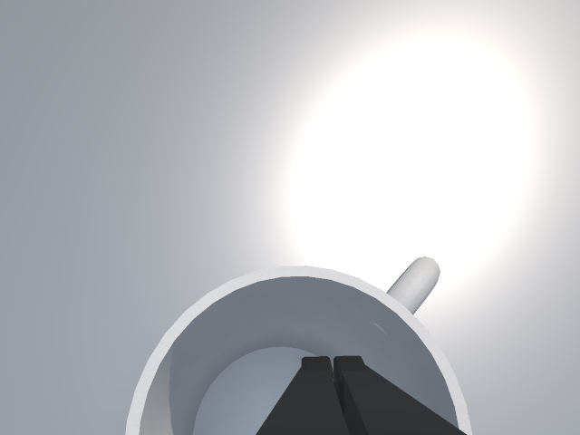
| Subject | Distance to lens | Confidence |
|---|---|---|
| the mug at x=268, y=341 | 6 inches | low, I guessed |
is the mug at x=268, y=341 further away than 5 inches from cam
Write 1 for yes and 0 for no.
1

